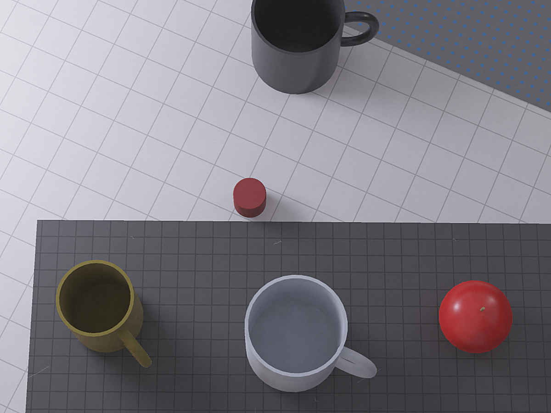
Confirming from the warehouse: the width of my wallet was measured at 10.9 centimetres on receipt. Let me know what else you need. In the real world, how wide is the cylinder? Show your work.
Distance: about 115.5 cm
Opposite edges: (233, 197), (266, 197)
Size in the image = 266 - 233 = 33 px
Focal length: about 1200 px
Actual size = distance * size in the image / focal length = 115.5 * 33 / 1200 = 3.2 cm
